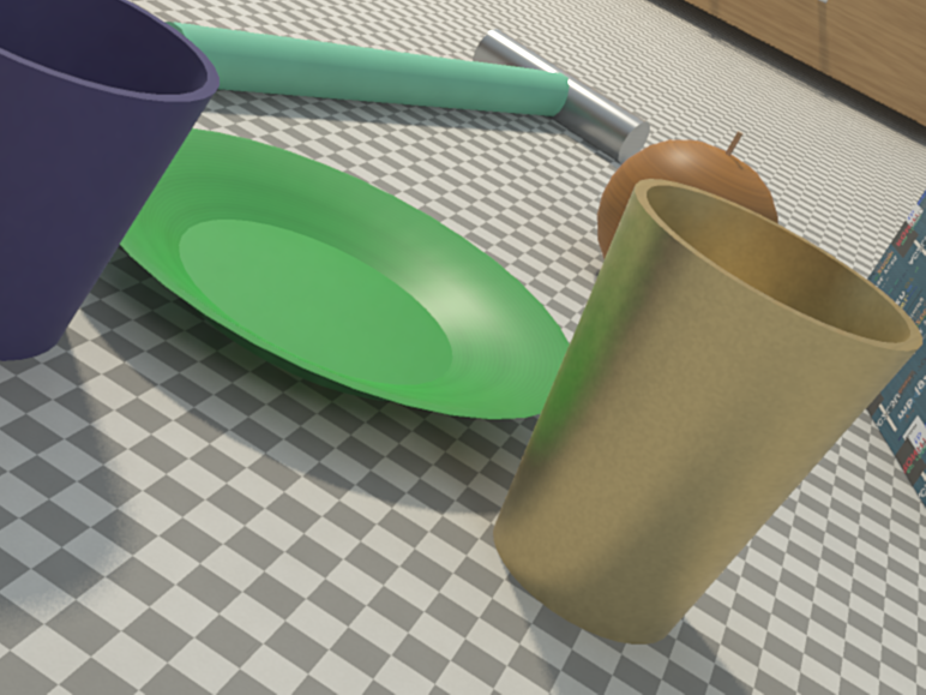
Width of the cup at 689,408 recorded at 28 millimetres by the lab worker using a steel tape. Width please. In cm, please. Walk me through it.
Real size = 2.8 cm (your figure)
Answer: 2.8 cm
